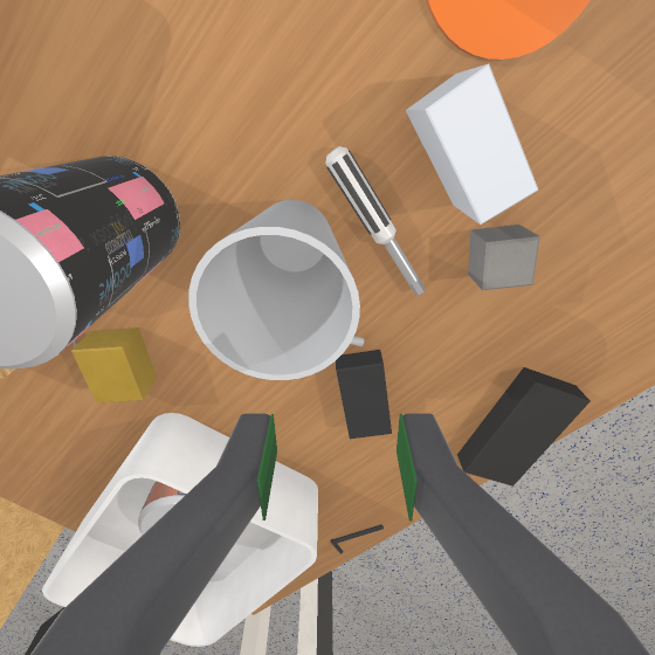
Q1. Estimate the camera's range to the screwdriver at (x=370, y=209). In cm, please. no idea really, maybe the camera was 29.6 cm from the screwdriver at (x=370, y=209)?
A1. 22.3 cm

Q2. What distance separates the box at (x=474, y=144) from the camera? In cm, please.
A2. 17.5 cm

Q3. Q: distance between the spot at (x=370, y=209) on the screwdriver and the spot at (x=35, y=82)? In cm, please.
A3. 19 cm

